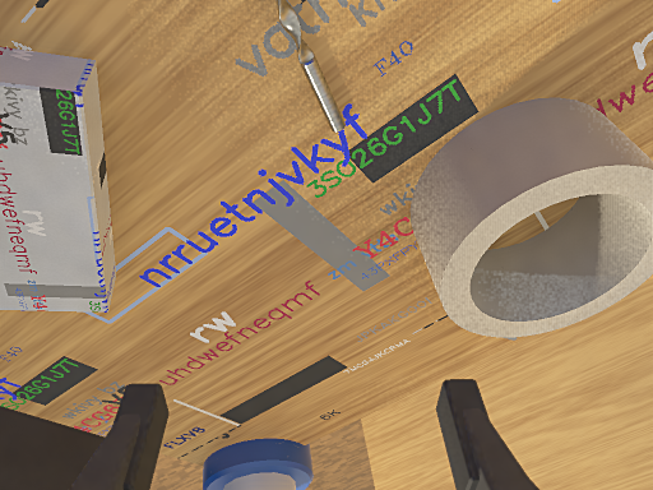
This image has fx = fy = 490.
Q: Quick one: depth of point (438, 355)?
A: 33.4 cm
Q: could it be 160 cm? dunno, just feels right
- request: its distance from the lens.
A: 33.4 cm
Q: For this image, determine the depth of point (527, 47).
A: 18.6 cm
